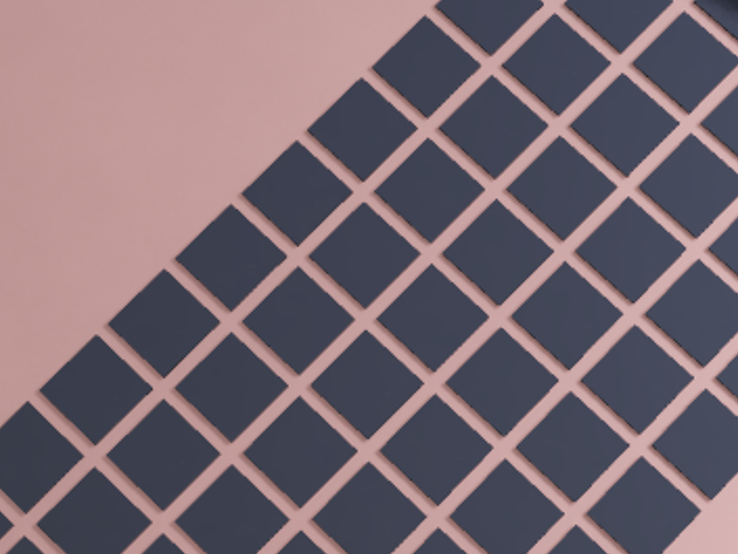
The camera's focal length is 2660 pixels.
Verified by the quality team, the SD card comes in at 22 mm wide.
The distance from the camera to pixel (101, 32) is 551 mm.
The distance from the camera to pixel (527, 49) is 548 mm.
